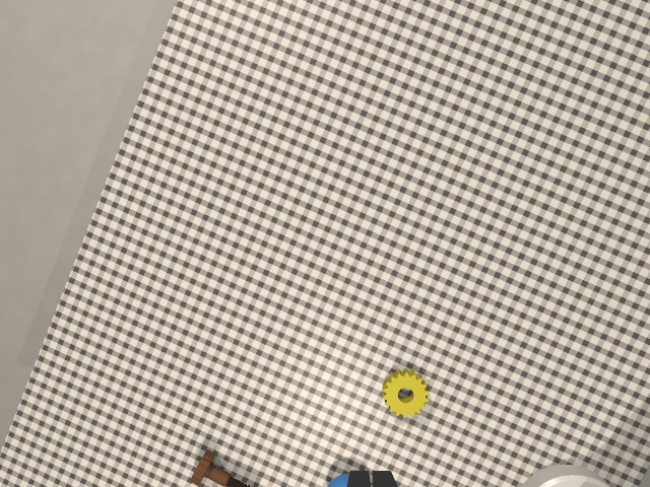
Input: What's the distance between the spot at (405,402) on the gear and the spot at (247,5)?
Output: Roughly 36.4 centimetres.
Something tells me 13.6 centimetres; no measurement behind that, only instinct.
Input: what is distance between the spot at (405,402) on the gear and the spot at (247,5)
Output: Roughly 36.4 centimetres.
